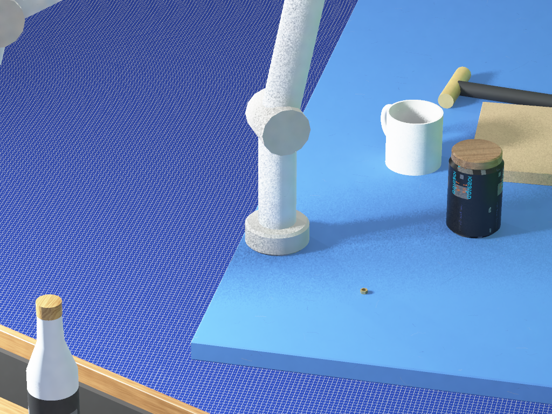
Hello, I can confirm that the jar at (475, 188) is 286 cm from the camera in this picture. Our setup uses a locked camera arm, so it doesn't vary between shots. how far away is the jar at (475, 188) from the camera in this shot 286 cm
